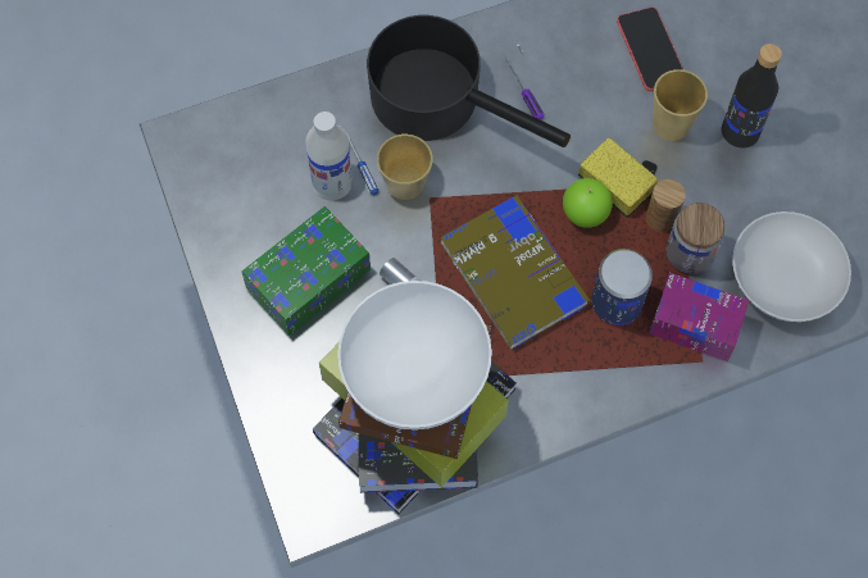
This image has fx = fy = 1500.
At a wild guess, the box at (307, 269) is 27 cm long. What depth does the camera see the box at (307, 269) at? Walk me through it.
Real span ≈ 16.0 cm
Opposite edges: (262, 305), (351, 233)
Apparent span = √((351 − 262)² + (305 − 233)²) = 114 px
Distance from the camera = focal length × real span ÷ apparent span = 1500 × 16.0 ÷ 114 = 210.5 cm
